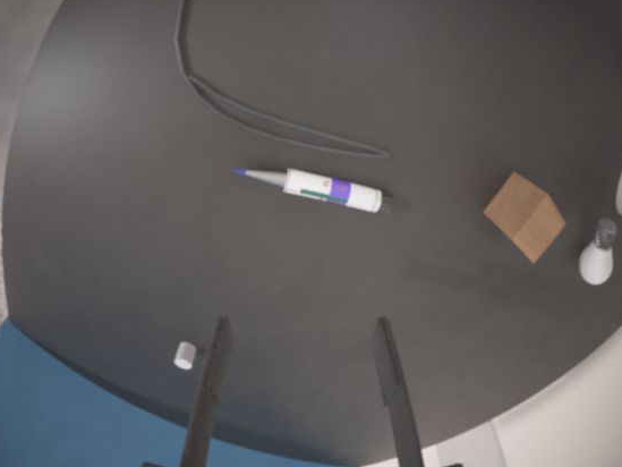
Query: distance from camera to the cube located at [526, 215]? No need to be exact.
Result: 15 cm, roughly.
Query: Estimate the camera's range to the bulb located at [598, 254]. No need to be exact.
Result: About 18 cm from the camera.
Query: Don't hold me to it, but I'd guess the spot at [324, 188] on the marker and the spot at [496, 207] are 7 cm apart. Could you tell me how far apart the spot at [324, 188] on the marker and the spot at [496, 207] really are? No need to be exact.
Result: Roughly 13 cm.
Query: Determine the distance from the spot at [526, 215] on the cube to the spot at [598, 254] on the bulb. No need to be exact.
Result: They're about 17 cm apart.
